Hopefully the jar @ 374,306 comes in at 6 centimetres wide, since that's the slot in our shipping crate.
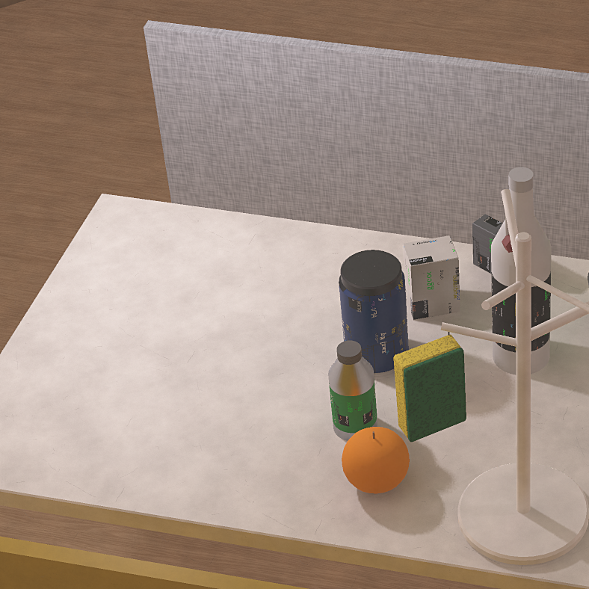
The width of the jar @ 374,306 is 8 centimetres.
